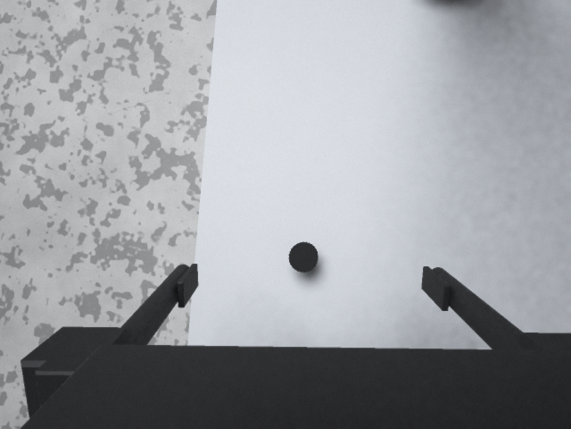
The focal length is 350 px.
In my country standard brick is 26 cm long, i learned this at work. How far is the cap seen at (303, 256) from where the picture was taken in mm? 224 millimetres
